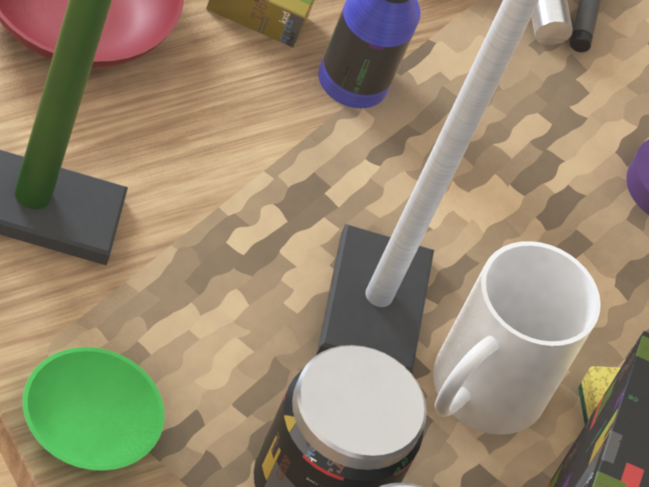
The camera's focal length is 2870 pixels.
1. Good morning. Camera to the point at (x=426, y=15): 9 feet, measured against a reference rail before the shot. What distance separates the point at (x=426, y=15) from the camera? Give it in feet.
9
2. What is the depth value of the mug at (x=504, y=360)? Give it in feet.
8
